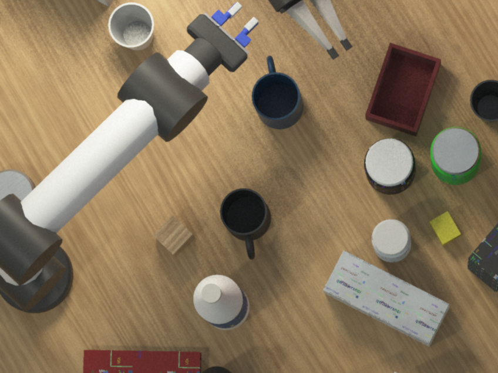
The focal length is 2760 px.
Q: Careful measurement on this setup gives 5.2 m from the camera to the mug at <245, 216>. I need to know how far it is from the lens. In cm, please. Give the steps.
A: Distance = 520.0 cm (as stated)
So the depth is 520.0 cm.
